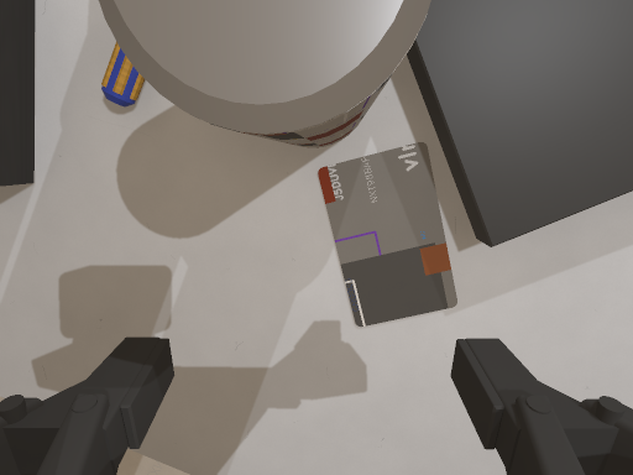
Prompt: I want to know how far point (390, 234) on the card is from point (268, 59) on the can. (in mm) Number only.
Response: 148

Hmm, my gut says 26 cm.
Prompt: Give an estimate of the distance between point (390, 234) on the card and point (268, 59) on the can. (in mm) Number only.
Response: 148

